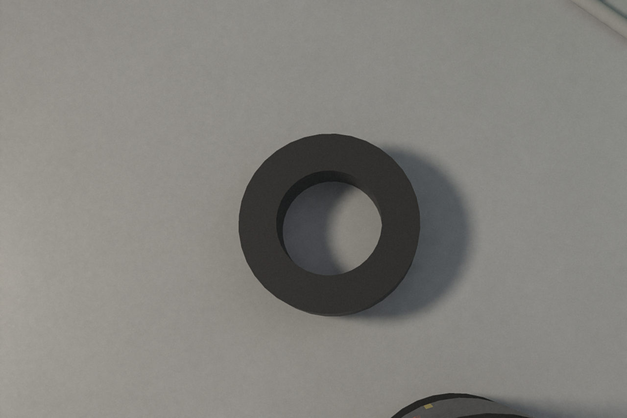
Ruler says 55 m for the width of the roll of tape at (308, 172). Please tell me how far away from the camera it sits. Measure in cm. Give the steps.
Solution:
55 m can't be right, so I'll go by the picture.
Actual span ~ 5.5 cm
Endpoints: (250, 179), (409, 268)
Span in the image = sqrt((409 - 250)**2 + (268 - 179)**2) = 182 px
Focal length ~ 980 px
Depth = focal length * actual span / span in the image = 980 * 5.5 / 182 = 29.6 cm
